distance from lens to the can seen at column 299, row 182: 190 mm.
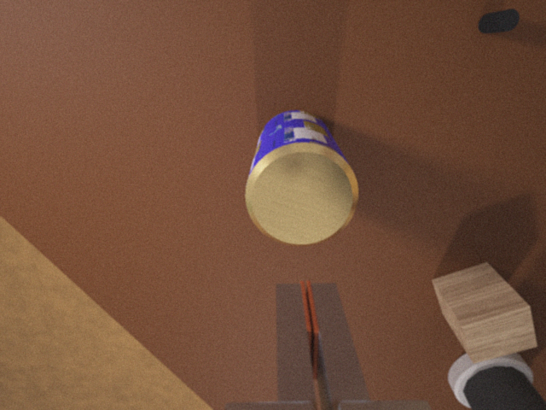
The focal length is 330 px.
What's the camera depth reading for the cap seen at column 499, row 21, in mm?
238 mm
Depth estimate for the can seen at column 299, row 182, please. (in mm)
190 mm
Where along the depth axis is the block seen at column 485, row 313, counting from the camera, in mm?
305 mm
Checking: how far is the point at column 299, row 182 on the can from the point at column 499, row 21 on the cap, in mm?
195 mm
